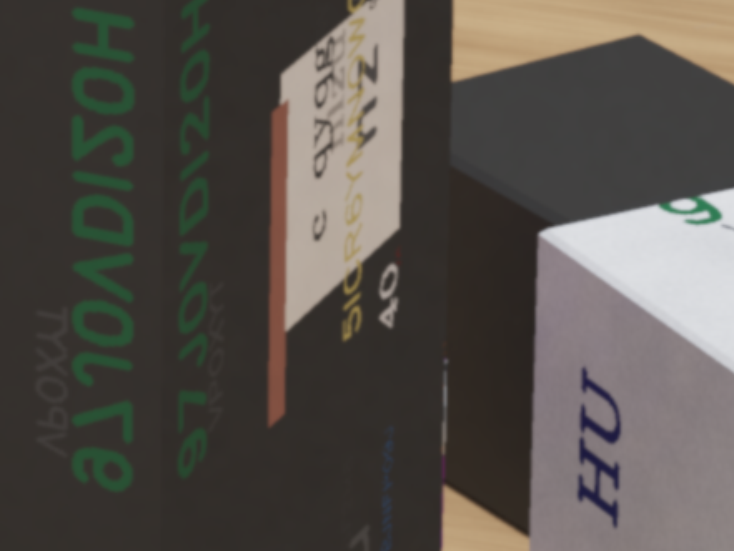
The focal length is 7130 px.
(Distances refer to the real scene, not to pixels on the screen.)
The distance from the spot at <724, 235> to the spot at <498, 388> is 8.8 cm.
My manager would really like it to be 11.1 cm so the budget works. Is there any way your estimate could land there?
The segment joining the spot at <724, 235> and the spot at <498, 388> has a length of 8.8 cm.
